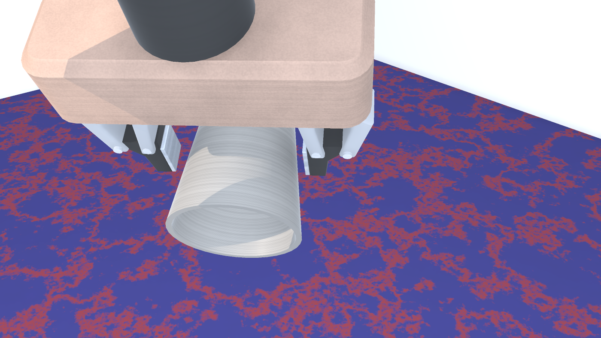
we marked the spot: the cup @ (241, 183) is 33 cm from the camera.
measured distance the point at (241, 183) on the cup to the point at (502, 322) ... 196 cm
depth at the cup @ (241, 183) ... 33 cm
